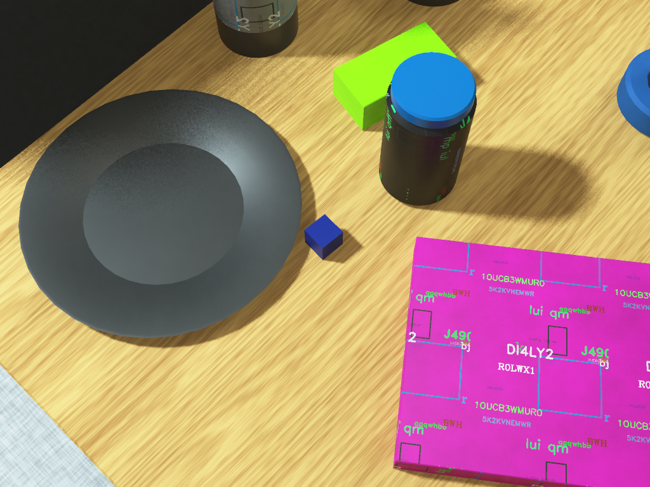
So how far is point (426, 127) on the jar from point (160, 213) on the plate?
27.6 cm
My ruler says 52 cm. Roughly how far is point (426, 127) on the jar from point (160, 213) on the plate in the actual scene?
52 cm
